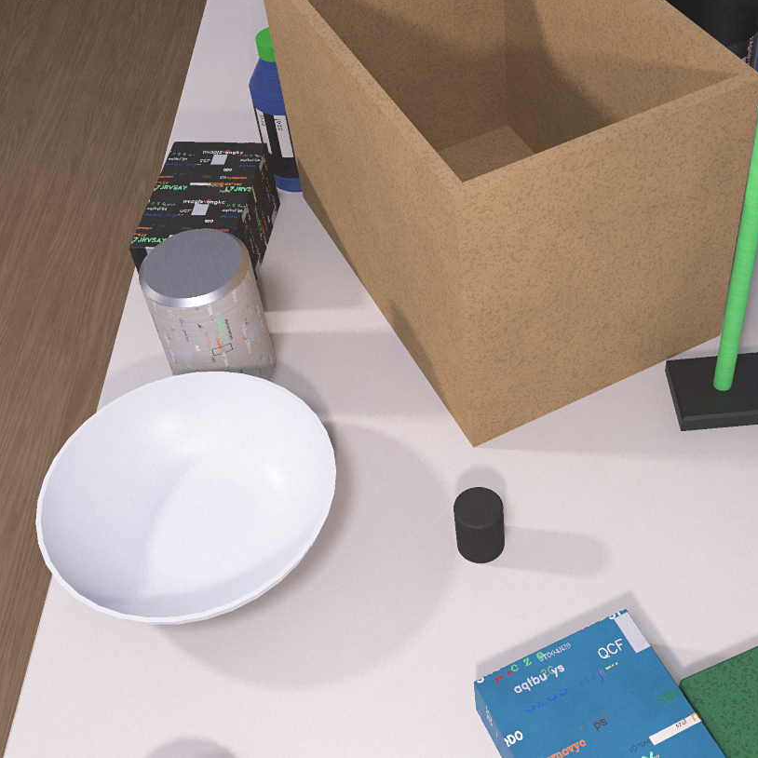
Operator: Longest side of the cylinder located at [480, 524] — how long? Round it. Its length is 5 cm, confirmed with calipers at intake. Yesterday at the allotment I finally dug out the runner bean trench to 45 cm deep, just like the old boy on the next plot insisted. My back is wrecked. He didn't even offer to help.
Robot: 5 cm.
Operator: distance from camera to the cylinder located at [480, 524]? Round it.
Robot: 71 cm.
